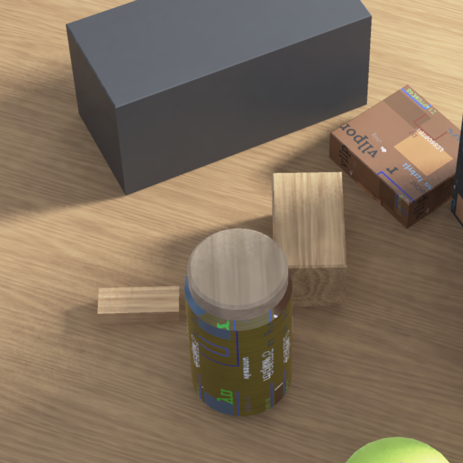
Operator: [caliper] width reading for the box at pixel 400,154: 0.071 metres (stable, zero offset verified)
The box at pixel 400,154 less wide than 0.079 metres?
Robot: Yes.
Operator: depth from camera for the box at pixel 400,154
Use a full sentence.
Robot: The z-distance from the camera to the box at pixel 400,154 is 0.947 metres.
